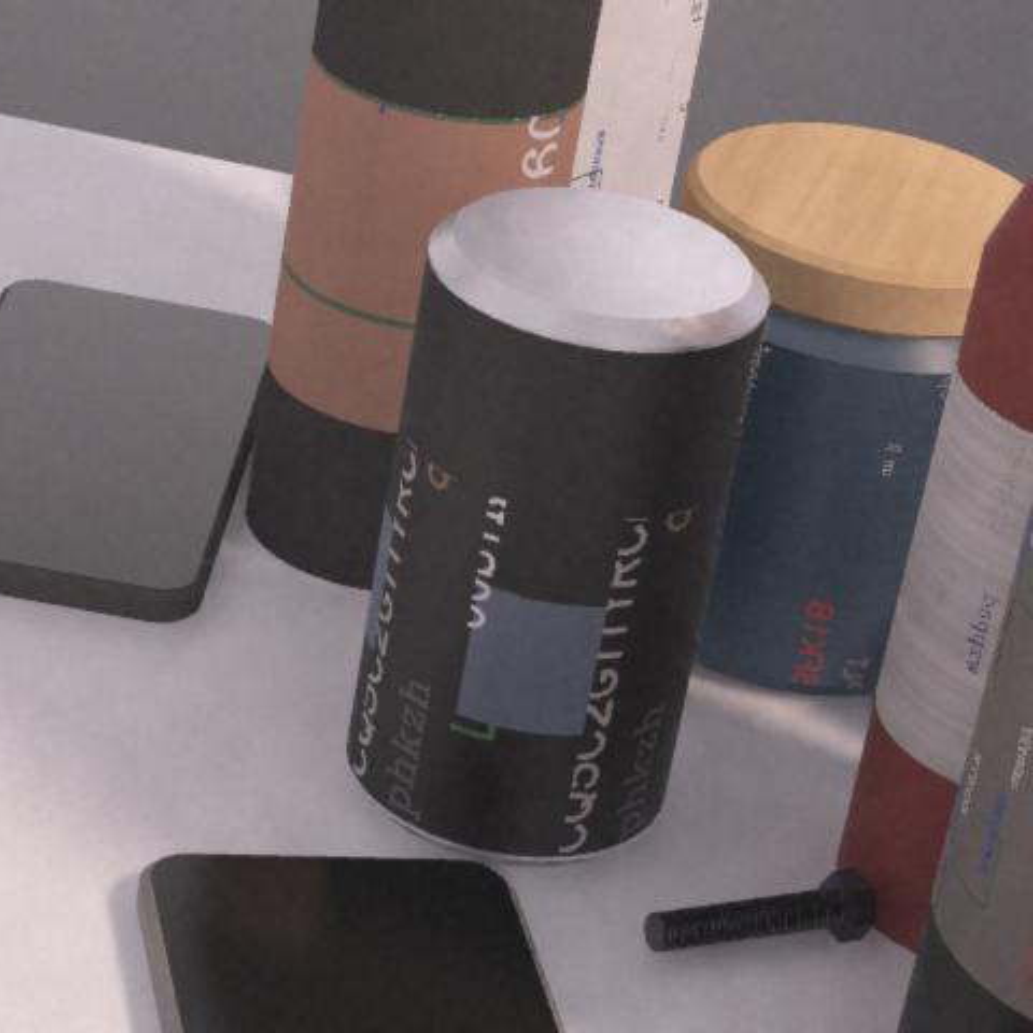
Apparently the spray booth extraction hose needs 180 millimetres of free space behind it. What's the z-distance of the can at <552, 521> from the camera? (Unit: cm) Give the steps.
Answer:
Actual size ~ 6.4 cm
Edge pixels: (388, 500), (715, 554)
Size in the image = sqrt((715 - 388)**2 + (554 - 500)**2) = 331 px
Focal length ~ 3770 px
Distance = focal length * actual size / size in the image = 3770 * 6.4 / 331 = 72.9 cm
